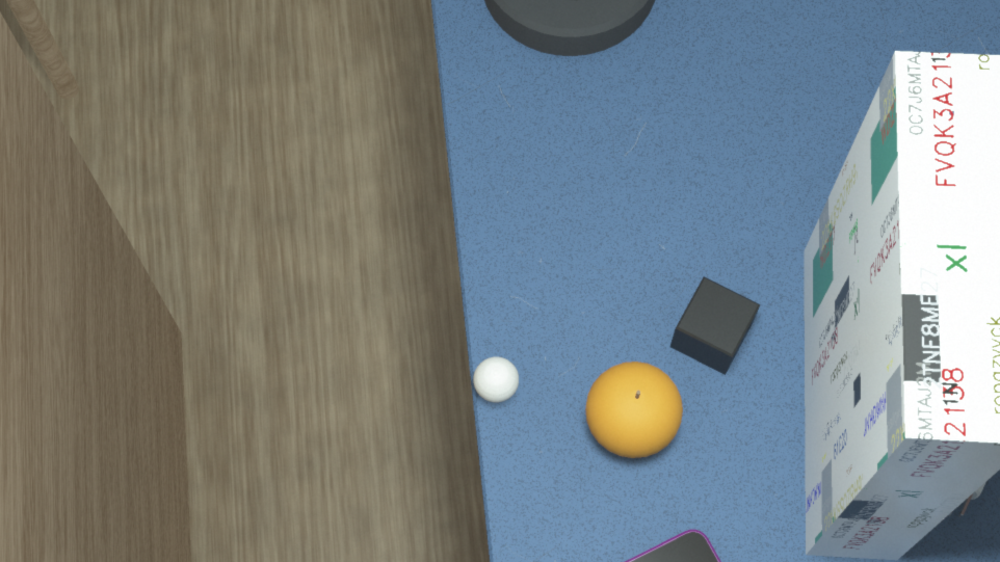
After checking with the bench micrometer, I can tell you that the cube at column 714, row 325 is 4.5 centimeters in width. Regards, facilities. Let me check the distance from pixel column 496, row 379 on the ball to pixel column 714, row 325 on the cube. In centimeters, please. 15.6 cm
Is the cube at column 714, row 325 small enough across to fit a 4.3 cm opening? No
